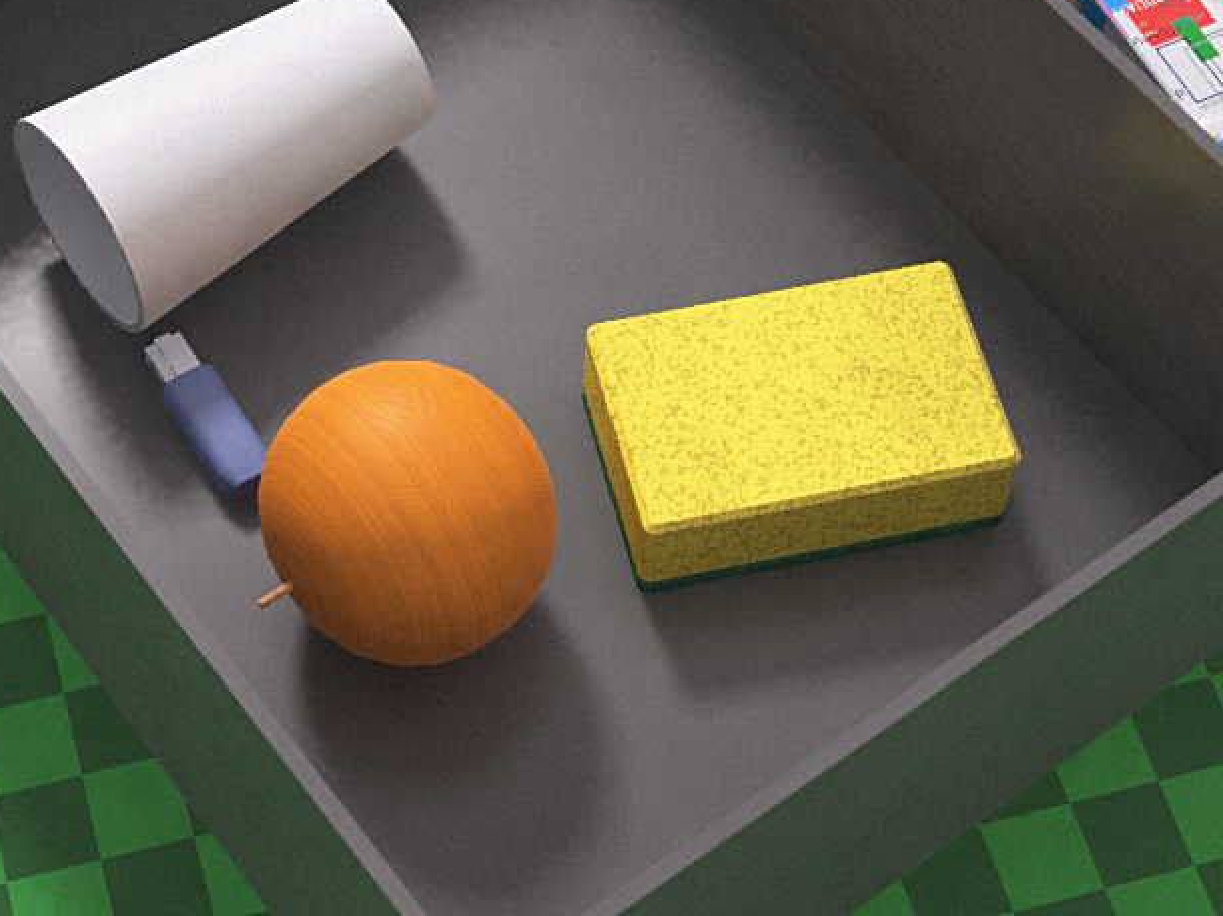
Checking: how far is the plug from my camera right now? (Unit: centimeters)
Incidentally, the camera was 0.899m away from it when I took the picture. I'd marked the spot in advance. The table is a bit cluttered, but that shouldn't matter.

That's 89.9 cm.

